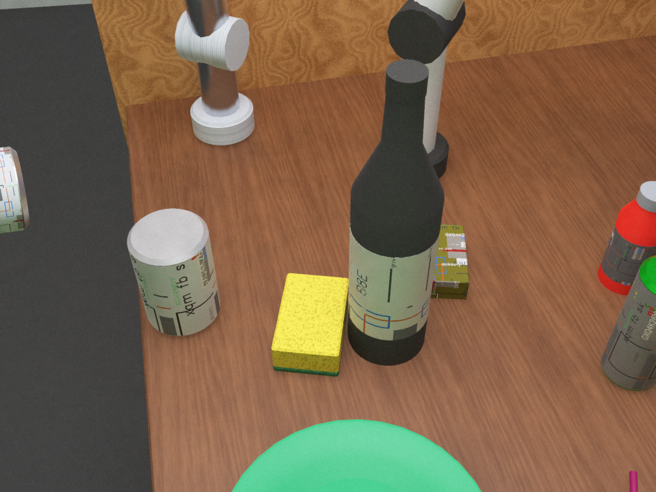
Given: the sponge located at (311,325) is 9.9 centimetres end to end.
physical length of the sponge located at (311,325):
9.9 centimetres.
